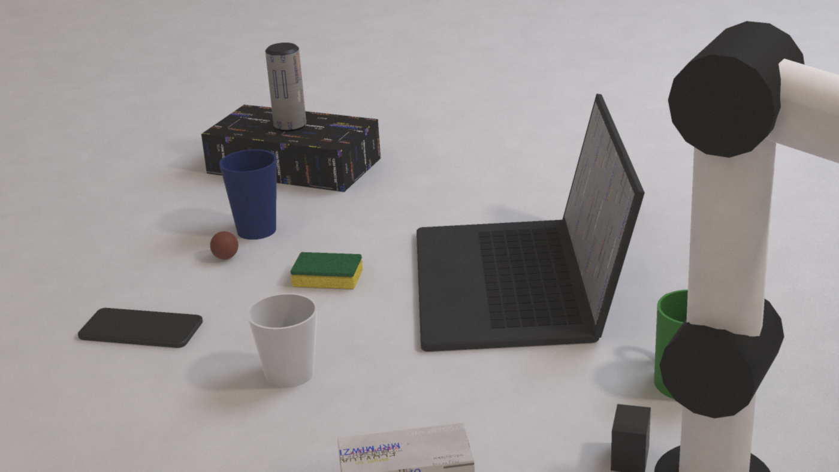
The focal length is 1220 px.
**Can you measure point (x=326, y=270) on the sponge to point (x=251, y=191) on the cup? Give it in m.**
0.19 meters

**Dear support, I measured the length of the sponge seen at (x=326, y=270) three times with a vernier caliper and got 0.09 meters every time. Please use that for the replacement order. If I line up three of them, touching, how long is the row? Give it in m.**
0.27 meters

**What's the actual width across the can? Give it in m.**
0.05 meters

